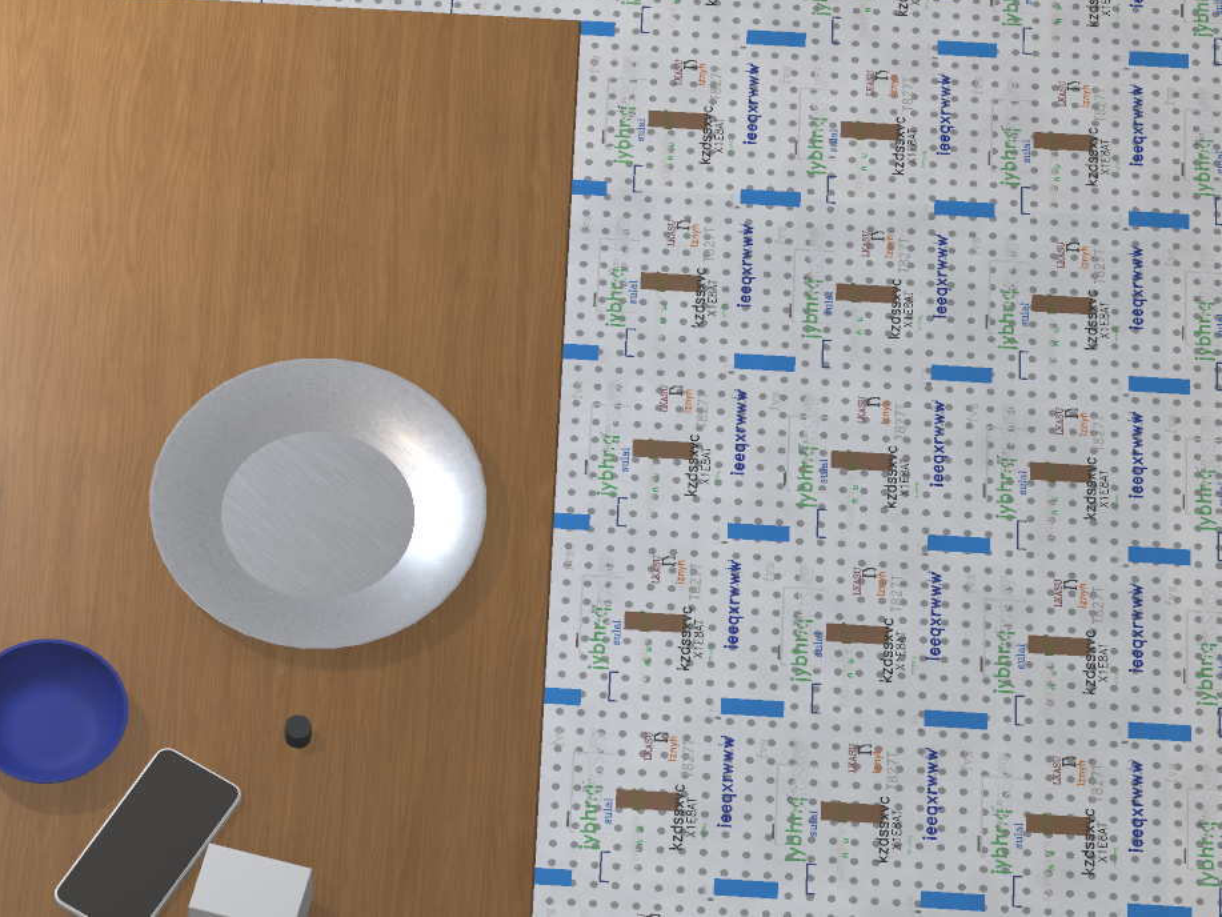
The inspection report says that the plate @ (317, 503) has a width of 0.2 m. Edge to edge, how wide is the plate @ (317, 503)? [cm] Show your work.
Actual size = 20.0 cm (as stated)
So the width is 20.0 cm.
